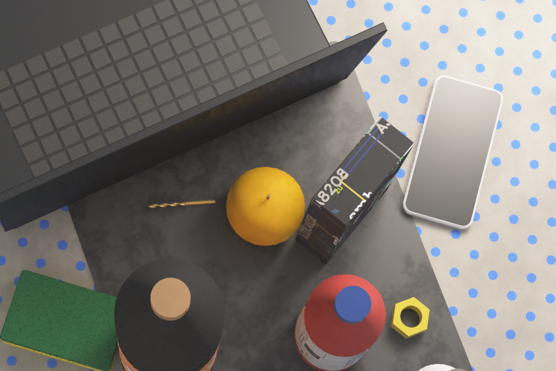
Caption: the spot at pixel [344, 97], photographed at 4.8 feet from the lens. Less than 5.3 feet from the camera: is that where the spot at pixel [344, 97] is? yes
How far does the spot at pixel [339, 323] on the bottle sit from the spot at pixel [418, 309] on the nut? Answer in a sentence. The distance from the spot at pixel [418, 309] on the nut to the spot at pixel [339, 323] on the bottle is 0.5 feet.
